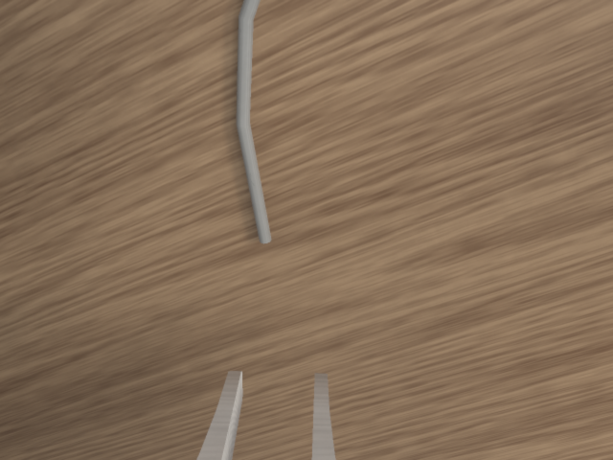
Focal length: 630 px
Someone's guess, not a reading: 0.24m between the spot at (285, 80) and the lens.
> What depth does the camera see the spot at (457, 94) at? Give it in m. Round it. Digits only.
0.2
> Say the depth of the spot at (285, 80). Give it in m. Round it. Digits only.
0.2
